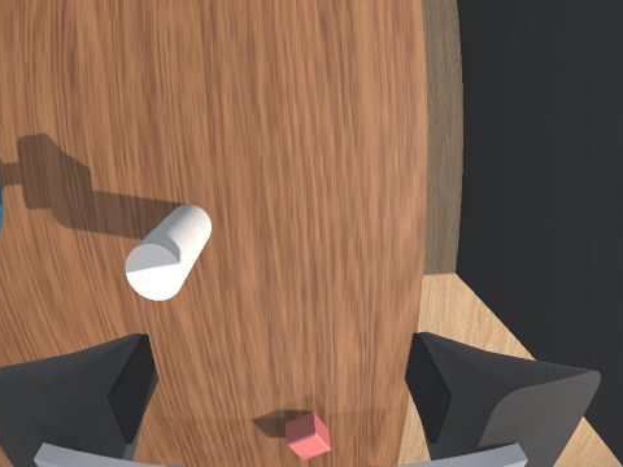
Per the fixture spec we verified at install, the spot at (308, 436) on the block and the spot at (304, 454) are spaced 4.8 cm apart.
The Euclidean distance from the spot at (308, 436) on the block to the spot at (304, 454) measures 4.8 cm.
